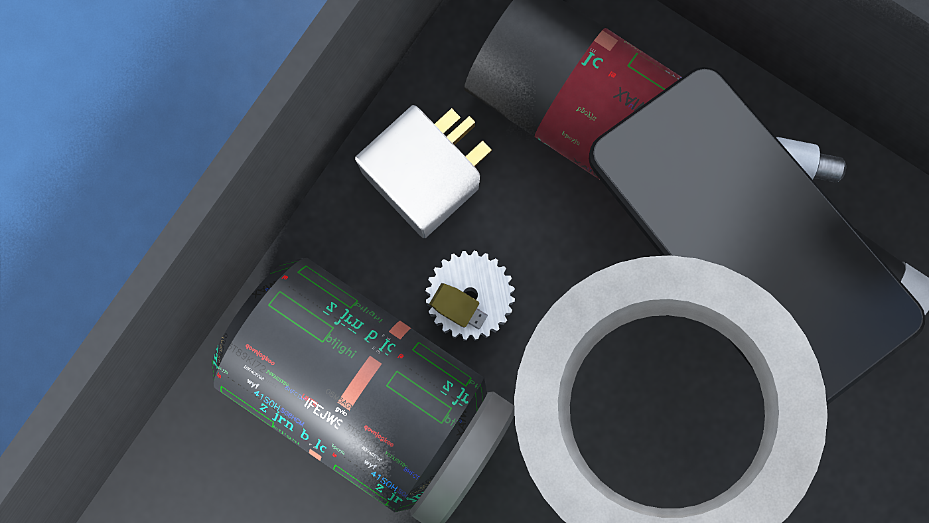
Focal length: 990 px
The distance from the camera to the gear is 0.468 m.
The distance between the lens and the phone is 0.406 m.
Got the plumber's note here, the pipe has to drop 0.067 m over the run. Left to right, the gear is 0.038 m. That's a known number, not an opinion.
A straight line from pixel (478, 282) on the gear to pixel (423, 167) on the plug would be 0.06 m long.
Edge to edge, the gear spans 0.038 m.
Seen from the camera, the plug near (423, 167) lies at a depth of 0.446 m.
